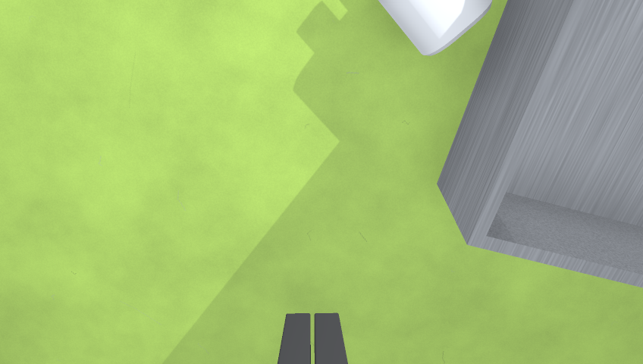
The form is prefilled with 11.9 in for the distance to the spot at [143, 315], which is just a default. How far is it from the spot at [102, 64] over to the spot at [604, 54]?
about 11.2 in
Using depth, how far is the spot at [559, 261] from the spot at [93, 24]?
about 11 in
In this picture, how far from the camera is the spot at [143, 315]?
about 14 in
